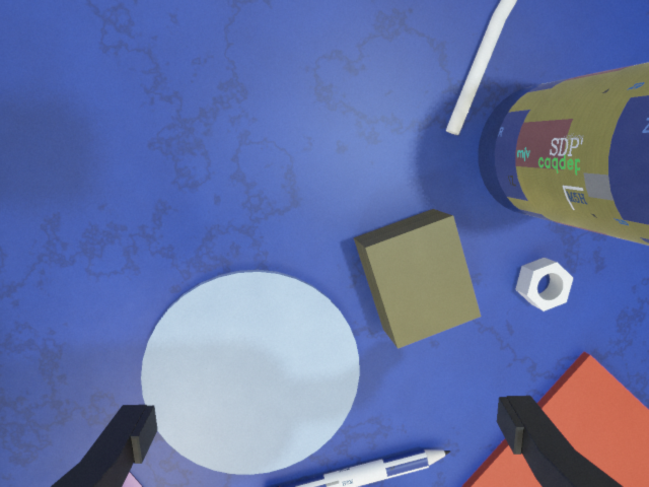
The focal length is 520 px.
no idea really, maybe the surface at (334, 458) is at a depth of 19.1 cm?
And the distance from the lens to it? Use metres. 0.235 m
